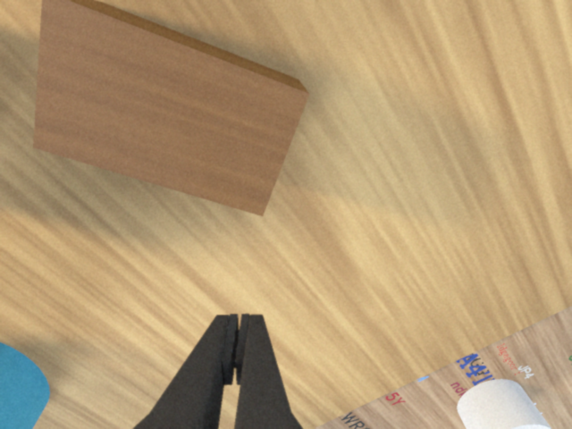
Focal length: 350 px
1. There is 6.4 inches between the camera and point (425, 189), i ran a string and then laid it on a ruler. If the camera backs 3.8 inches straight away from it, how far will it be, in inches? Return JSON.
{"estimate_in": 10.2}
